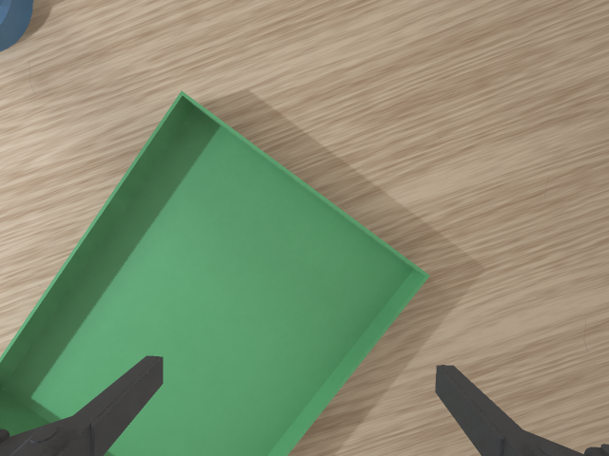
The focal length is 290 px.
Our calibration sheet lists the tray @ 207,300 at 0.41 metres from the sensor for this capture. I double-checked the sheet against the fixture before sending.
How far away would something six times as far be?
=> 2.46 metres
